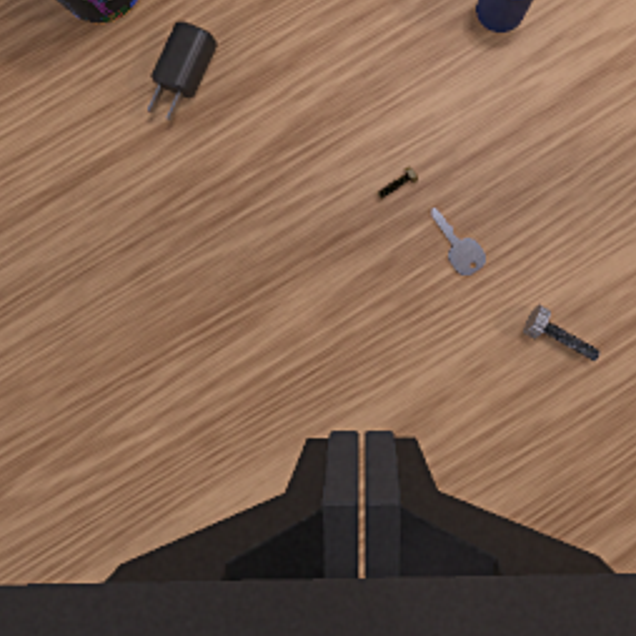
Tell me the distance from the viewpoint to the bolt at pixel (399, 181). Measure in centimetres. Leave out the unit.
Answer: 36.7
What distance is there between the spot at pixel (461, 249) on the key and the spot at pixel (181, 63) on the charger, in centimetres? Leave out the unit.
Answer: 20.1
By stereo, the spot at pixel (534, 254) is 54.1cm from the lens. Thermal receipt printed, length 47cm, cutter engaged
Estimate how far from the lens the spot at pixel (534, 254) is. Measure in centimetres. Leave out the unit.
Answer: 54.1
